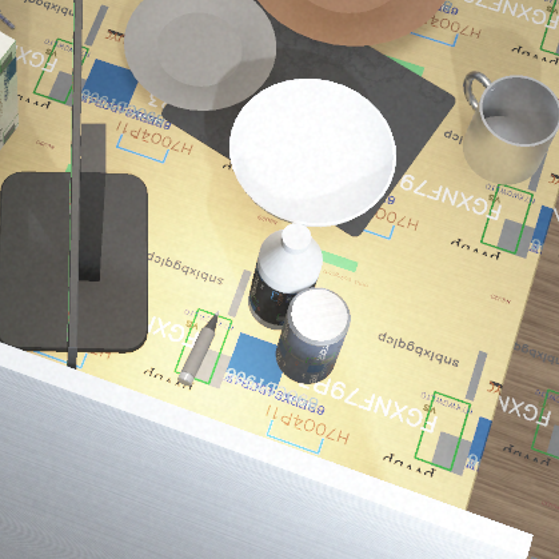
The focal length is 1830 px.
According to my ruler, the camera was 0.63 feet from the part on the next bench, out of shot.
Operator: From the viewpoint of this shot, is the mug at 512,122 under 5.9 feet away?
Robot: nope
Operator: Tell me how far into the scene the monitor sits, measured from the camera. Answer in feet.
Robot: 6.9 feet
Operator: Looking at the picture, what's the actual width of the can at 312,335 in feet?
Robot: 0.2 feet
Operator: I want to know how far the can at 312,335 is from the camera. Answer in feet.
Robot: 6.3 feet
